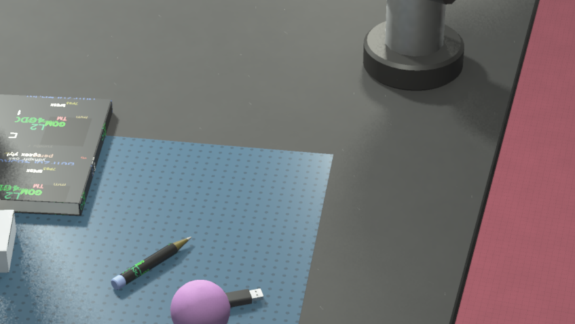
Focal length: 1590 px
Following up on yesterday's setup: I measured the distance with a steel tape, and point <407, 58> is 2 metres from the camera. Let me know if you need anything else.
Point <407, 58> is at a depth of 2 metres.
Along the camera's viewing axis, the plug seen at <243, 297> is 1.7 metres out.
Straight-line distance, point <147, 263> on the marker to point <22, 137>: 0.3 metres.
